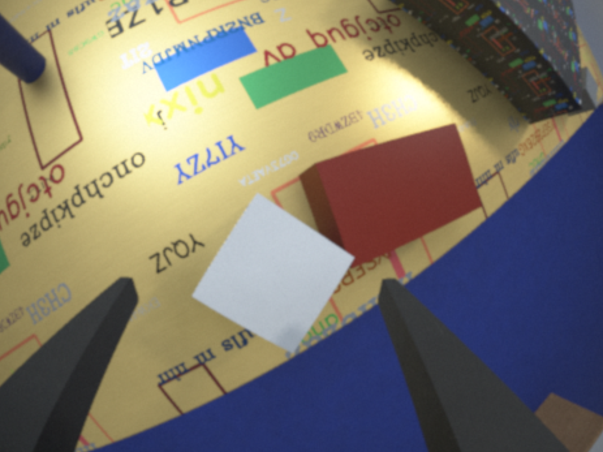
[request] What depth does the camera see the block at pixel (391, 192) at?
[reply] 16.8 cm
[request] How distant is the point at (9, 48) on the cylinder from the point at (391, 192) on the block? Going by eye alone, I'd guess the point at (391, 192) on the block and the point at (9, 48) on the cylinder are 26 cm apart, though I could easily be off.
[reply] 26.9 cm
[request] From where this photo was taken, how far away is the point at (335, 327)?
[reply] 20.5 cm
